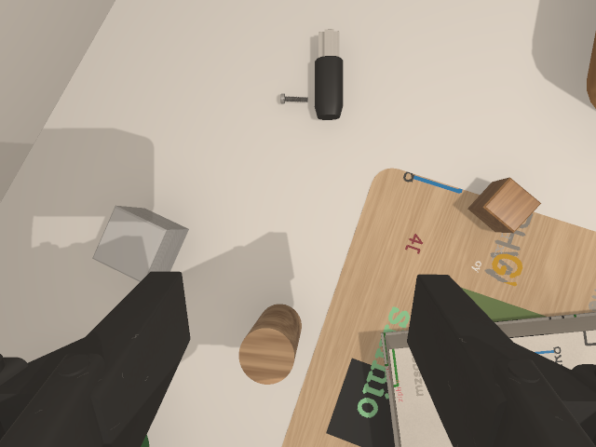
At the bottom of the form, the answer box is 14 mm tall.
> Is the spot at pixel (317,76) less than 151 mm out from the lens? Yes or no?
no
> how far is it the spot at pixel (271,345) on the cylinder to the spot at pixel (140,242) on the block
86 mm
